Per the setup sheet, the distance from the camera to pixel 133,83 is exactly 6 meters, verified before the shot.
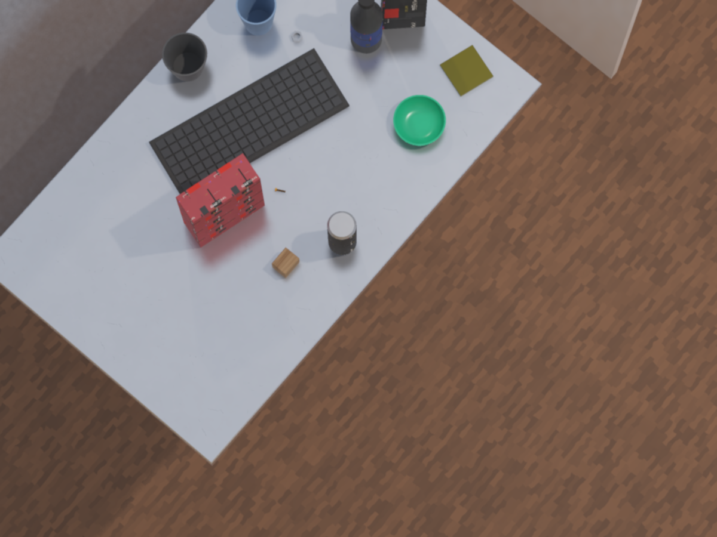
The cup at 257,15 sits 5.25 meters from the camera.
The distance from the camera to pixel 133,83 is 6 meters.
